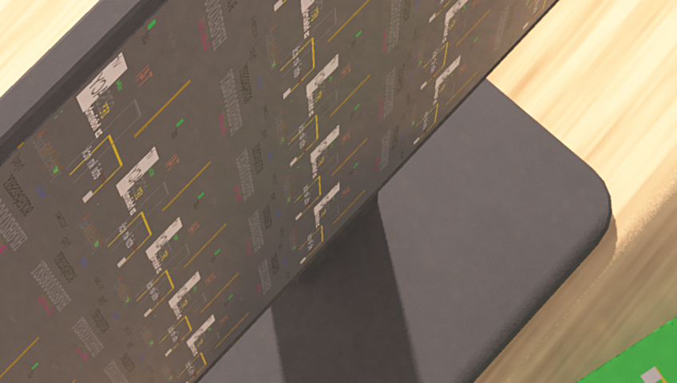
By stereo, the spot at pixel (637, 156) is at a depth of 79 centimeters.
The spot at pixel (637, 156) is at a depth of 79 centimeters.
